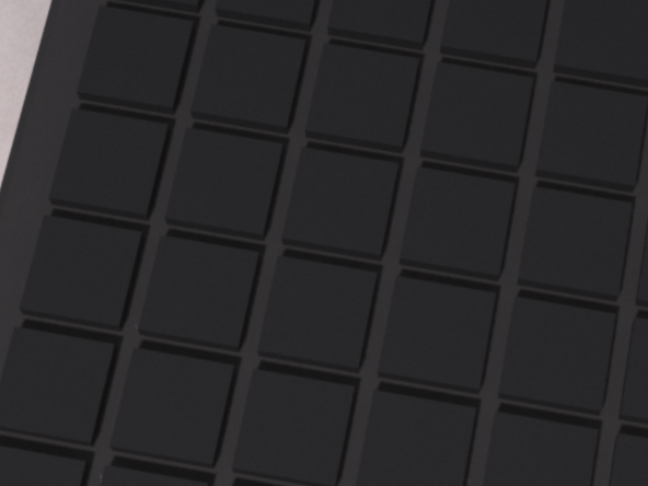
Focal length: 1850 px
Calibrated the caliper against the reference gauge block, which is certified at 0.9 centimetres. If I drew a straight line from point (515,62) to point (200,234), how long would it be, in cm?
Around 5.9 centimetres

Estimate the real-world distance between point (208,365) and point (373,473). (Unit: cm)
Around 3.1 centimetres

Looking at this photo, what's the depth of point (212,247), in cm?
Around 29.4 centimetres

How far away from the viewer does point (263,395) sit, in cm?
Around 28.6 centimetres

